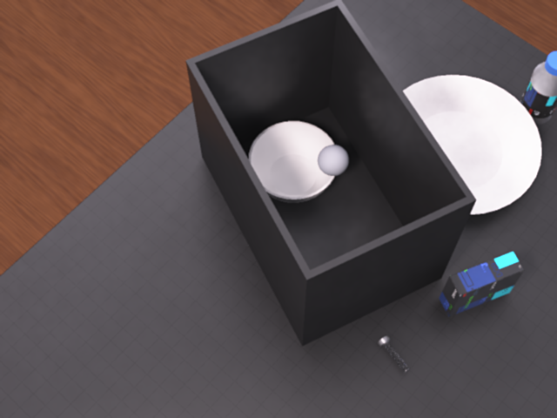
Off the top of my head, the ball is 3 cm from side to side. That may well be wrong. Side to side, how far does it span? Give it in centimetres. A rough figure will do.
About 4 cm.
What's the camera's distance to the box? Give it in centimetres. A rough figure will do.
About 100 cm.
